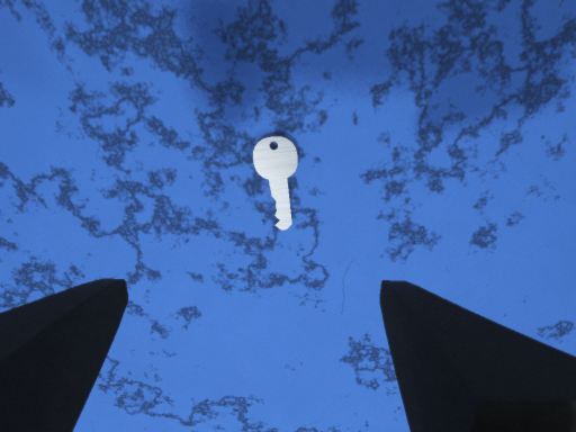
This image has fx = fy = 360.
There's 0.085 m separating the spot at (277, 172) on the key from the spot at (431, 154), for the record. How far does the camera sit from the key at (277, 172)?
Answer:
~0.2 m
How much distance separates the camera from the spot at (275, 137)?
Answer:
~0.192 m
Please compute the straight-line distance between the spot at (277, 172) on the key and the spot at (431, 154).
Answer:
0.085 m
